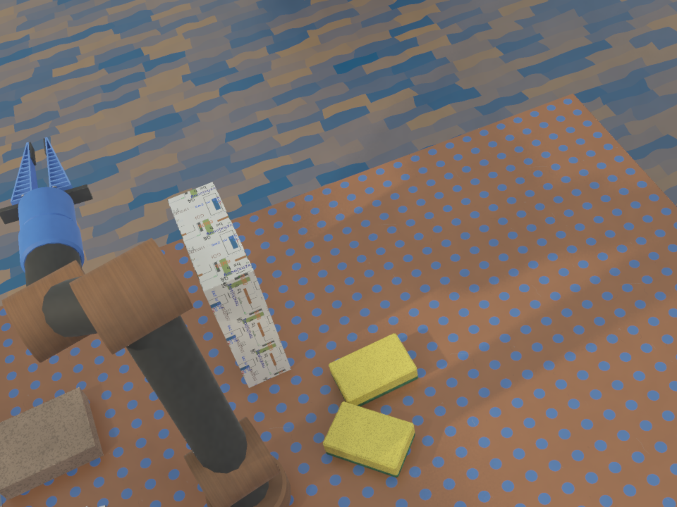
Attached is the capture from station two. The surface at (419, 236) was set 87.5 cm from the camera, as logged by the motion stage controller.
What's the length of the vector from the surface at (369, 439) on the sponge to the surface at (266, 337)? approximately 13 cm
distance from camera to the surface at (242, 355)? approximately 74.8 cm
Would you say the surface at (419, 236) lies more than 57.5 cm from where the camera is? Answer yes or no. yes
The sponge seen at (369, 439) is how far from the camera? approximately 71.3 cm
